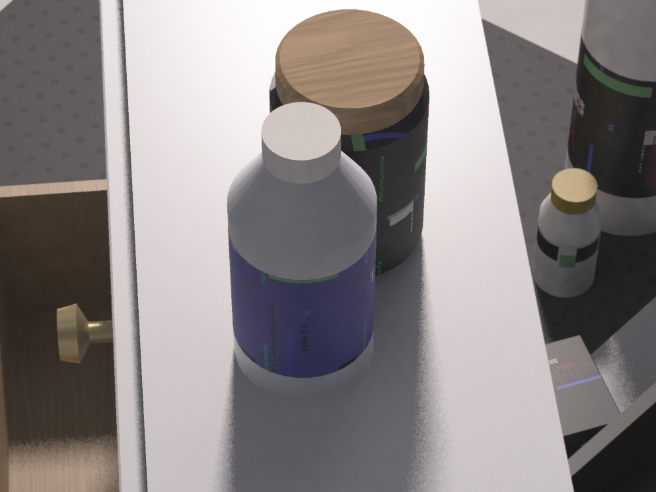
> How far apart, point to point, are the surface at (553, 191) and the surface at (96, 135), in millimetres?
It's about 358 mm.
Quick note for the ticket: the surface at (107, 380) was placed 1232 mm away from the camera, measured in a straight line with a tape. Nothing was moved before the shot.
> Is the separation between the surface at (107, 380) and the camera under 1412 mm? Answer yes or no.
yes
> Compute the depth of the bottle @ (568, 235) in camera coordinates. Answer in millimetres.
The camera is 1424 mm from the bottle @ (568, 235).
